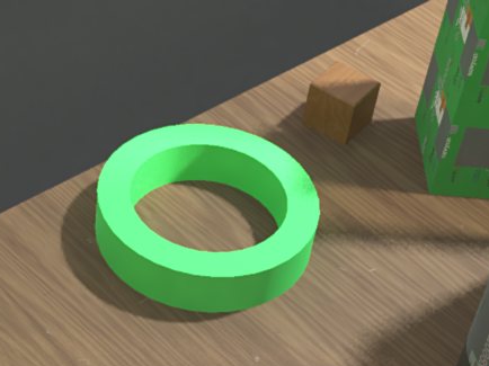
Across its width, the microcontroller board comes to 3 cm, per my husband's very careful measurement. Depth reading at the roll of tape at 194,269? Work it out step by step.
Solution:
Real size ~ 10.4 cm
Edges: (96, 218), (317, 218)
Size in the image = 317 - 96 = 221 px
Focal length ~ 1260 px
Distance from the camera = focal length * real size / size in the image = 1260 * 10.4 / 221 = 59.3 cm
